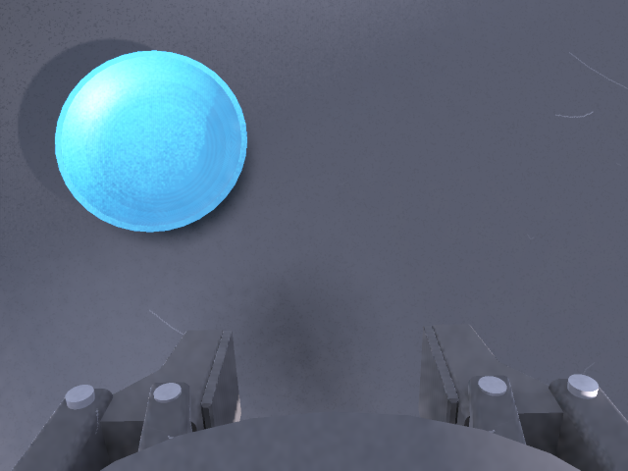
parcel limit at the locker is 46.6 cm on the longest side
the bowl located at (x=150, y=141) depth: 27.7 cm
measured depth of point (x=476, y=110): 29.9 cm
